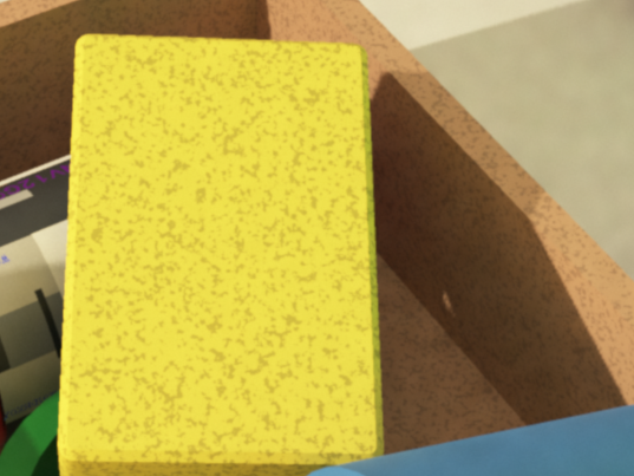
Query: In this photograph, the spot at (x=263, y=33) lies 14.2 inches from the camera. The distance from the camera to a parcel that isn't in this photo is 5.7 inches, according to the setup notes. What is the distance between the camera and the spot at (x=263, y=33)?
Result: 14.2 inches.
